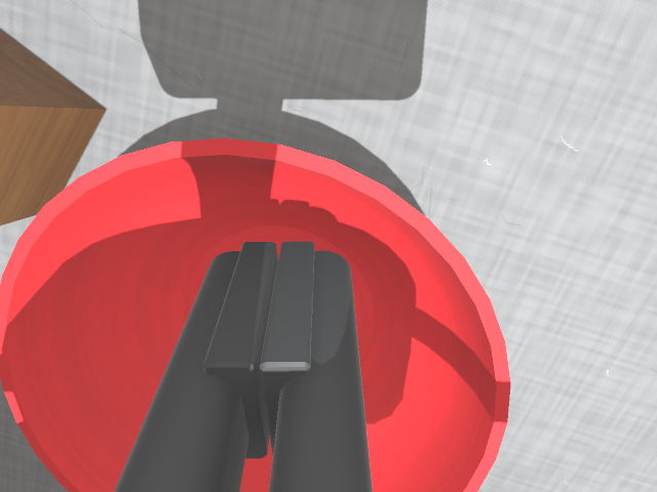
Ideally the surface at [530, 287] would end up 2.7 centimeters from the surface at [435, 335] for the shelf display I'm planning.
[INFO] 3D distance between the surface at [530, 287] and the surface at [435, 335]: 4.1 centimeters
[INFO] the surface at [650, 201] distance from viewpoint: 11.4 centimeters
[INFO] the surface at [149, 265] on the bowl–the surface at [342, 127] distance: 7.2 centimeters
